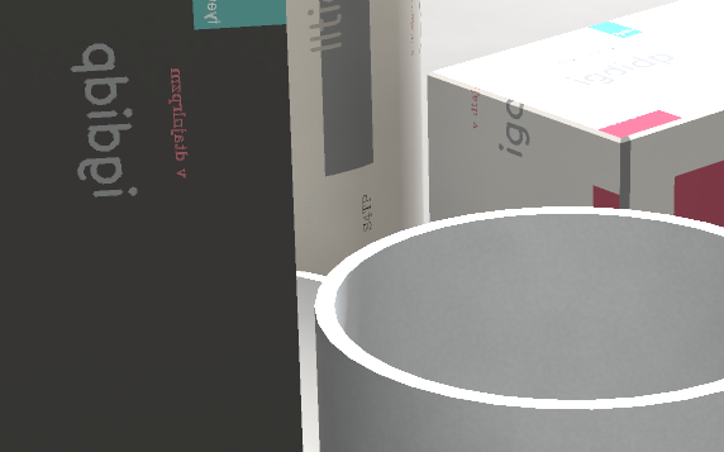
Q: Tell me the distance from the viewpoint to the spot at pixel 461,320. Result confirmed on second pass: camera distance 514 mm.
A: 514 mm
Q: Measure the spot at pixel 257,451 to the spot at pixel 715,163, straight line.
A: Roughly 392 mm
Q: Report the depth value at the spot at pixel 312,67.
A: Roughly 699 mm
